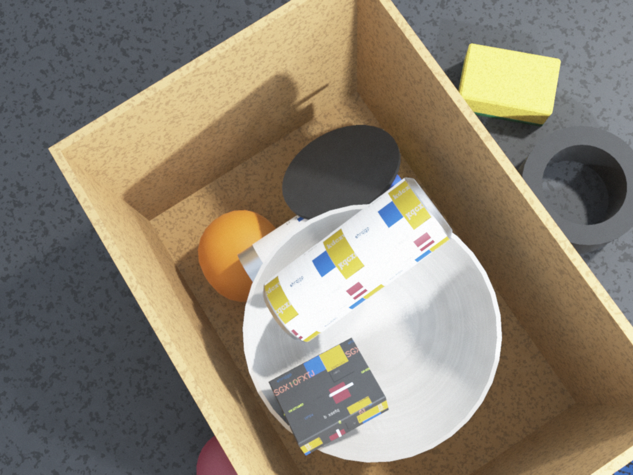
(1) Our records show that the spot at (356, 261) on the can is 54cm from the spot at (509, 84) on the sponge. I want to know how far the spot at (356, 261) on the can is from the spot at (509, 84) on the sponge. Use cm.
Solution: 54cm
